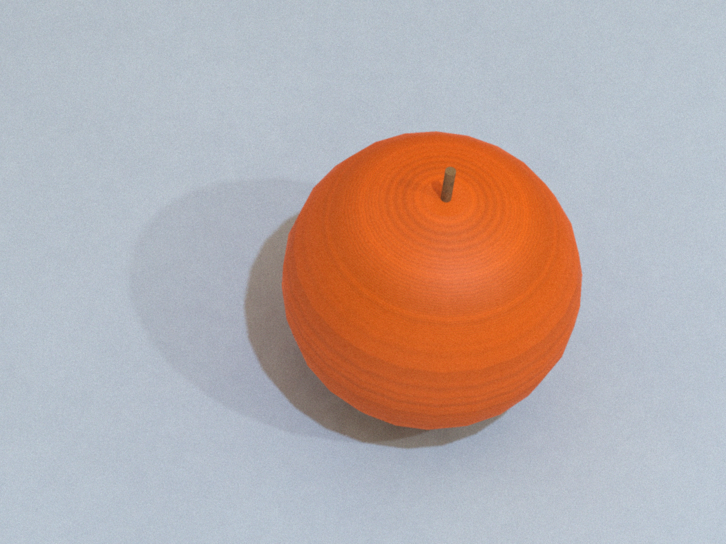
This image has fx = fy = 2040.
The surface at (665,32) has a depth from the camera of 591 millimeters.
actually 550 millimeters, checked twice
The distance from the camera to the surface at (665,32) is 550 millimeters.
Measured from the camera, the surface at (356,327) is 433 millimeters away.
